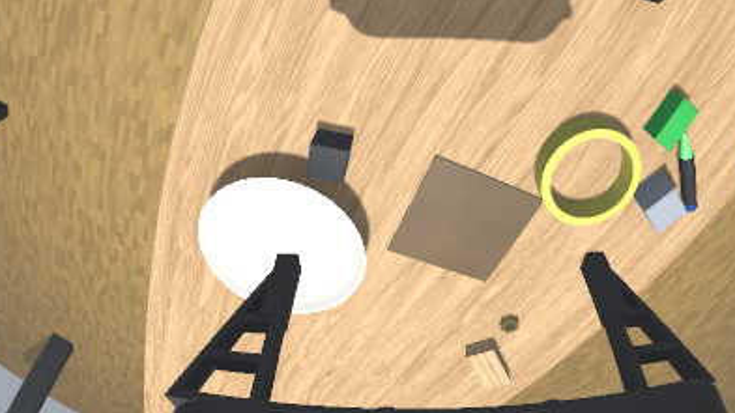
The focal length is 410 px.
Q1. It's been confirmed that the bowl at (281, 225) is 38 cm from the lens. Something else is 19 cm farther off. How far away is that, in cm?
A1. 57 cm

